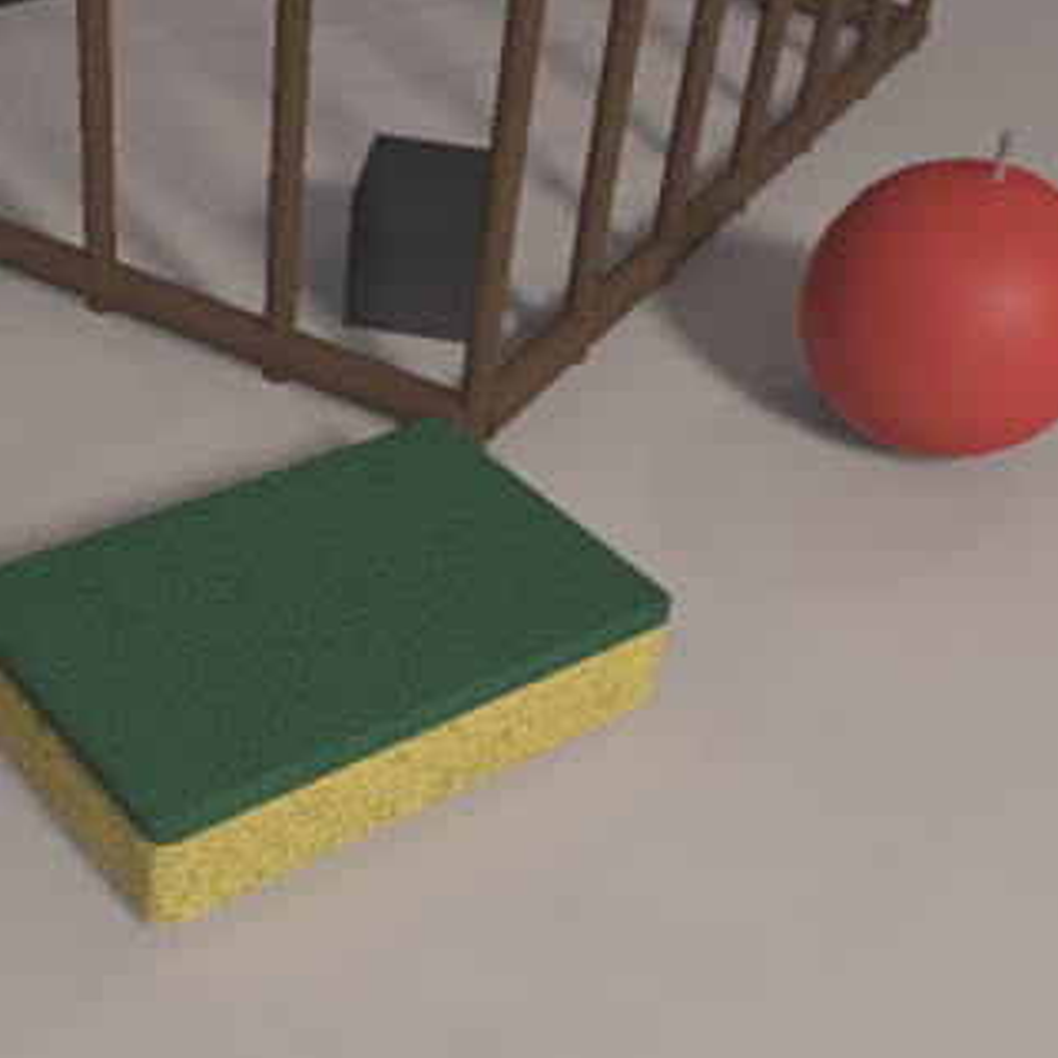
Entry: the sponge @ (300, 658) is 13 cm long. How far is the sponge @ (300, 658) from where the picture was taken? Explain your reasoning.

Physical span ~ 13.0 cm (given)
Edges: (27, 771), (570, 514)
Apparent span = sqrt((570 - 27)**2 + (771 - 514)**2) = 601 px
Focal length ~ 1820 px
Depth = focal length * physical span / apparent span = 1820 * 13.0 / 601 = 39.4 cm
